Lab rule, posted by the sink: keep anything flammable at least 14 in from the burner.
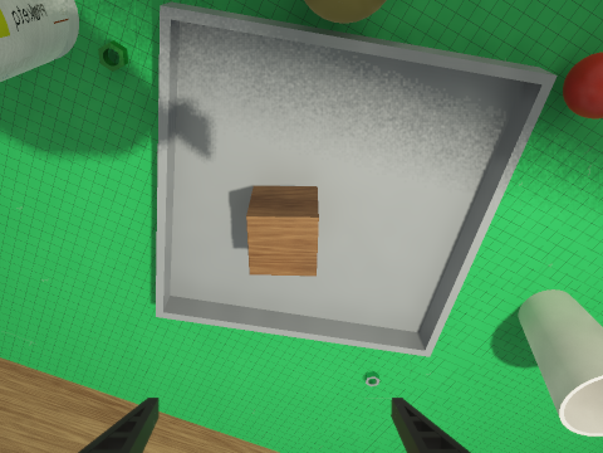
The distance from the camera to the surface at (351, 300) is 16 in.
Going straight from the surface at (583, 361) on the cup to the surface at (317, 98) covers 10 in.
